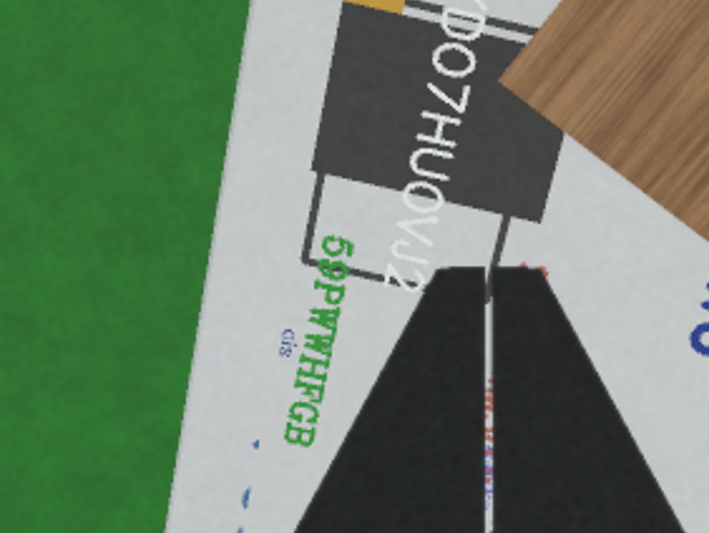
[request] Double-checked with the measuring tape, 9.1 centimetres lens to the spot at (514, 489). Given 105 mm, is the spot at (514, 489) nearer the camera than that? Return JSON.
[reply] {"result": true}
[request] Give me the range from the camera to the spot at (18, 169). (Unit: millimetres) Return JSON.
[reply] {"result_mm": 1077}
